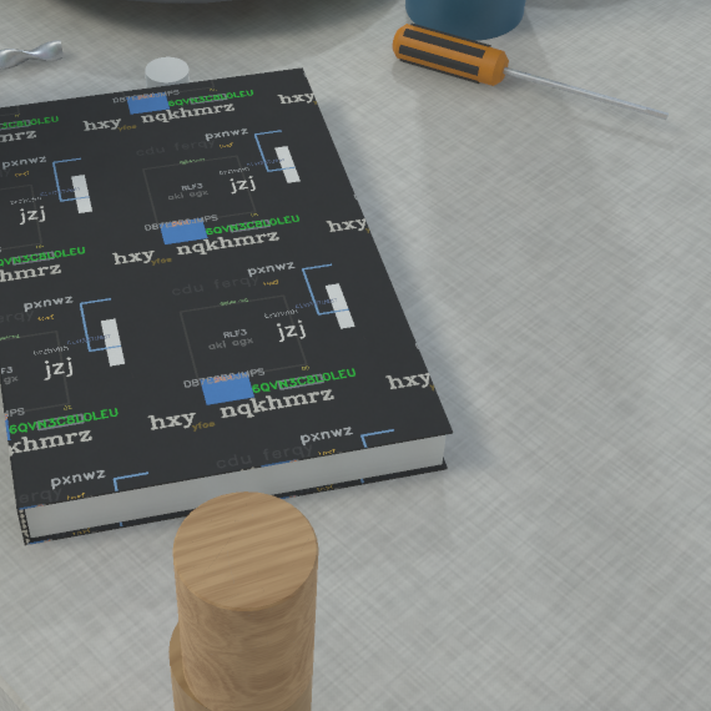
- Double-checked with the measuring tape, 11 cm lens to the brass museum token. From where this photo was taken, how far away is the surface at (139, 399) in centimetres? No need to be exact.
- Estimated at 49 cm.
